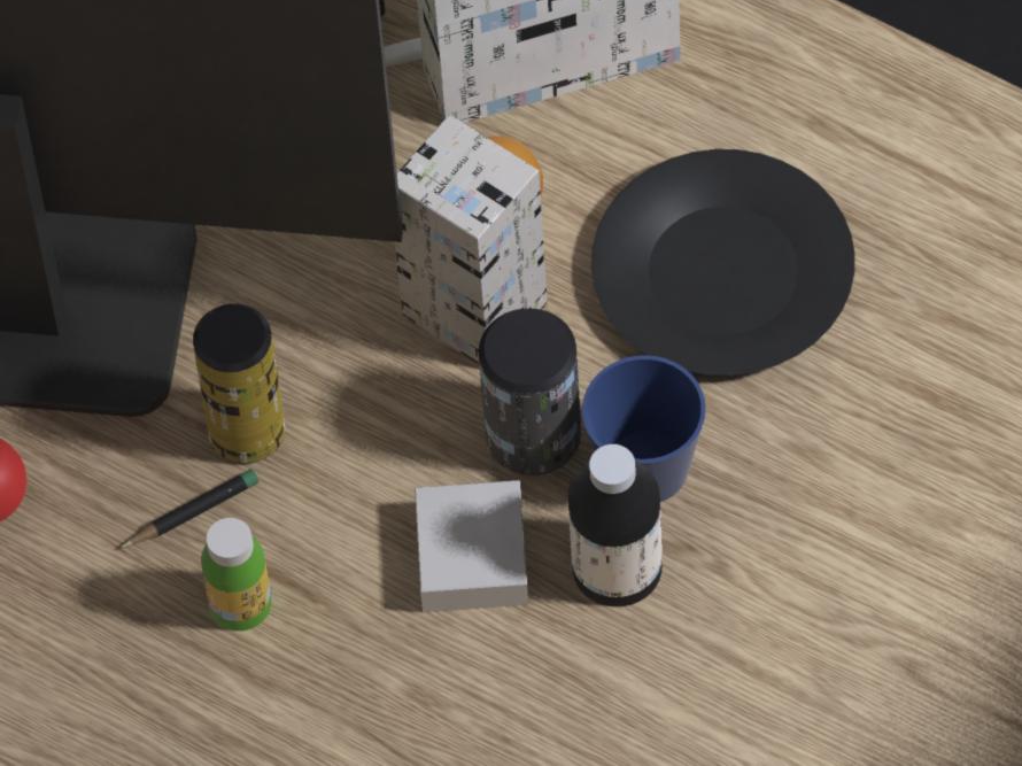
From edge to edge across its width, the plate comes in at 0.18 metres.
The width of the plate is 0.18 metres.
